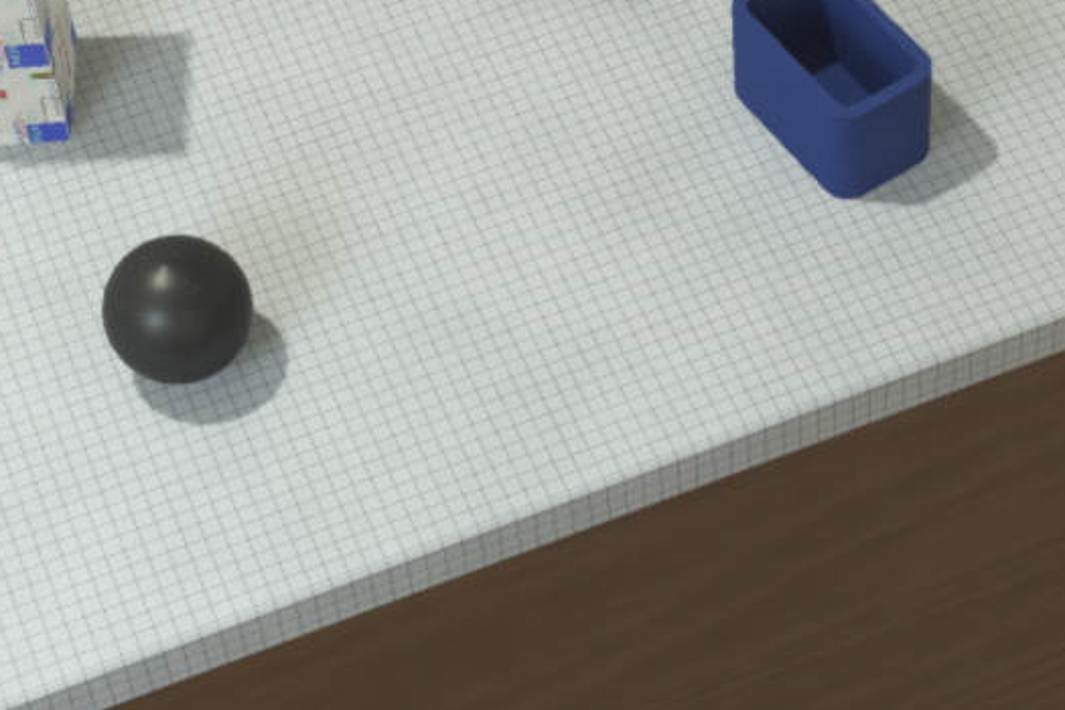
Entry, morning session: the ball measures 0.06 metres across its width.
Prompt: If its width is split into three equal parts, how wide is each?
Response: It works out to 0.02 metres.

